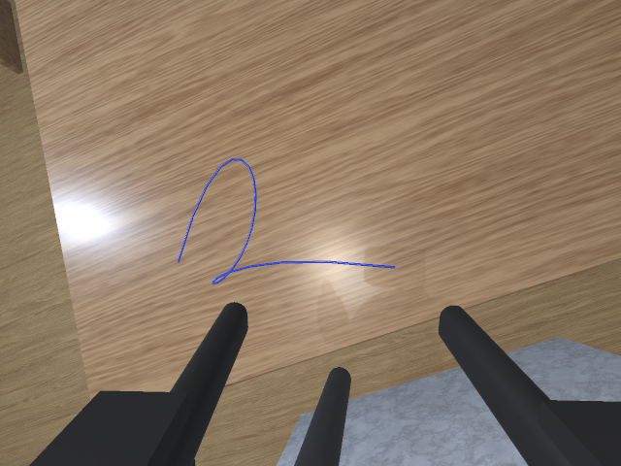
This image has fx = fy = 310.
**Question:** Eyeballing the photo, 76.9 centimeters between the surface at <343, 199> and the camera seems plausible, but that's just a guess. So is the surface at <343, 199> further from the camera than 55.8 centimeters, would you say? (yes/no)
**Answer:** no

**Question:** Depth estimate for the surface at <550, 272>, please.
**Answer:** 35.5 centimeters

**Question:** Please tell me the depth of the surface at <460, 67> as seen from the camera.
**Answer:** 40.4 centimeters

